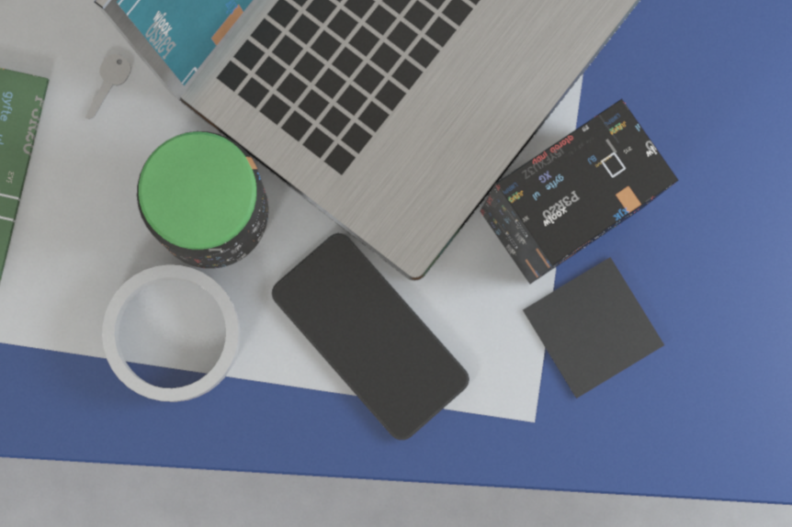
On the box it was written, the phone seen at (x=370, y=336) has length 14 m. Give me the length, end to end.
Roughly 14 cm. The 14 m figure must have the wrong number or unit.
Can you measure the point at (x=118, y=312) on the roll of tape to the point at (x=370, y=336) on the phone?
Approximately 17 cm.
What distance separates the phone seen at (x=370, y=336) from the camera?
Around 136 cm.
